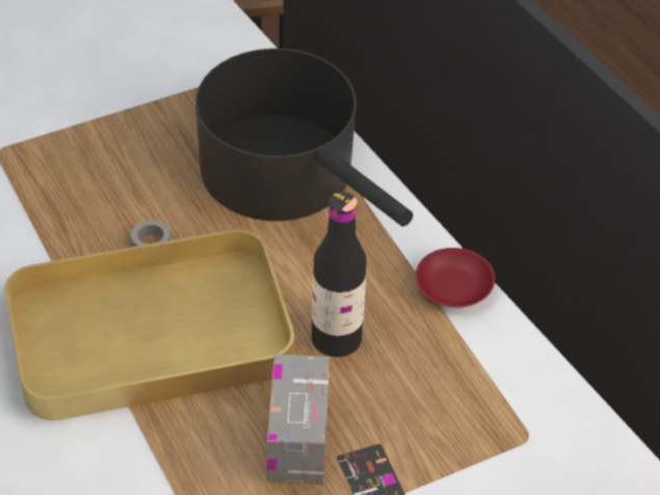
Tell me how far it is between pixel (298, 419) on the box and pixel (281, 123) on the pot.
0.55 metres
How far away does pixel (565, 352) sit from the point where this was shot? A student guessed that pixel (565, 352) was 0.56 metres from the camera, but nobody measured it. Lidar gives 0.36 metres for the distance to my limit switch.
2.51 metres
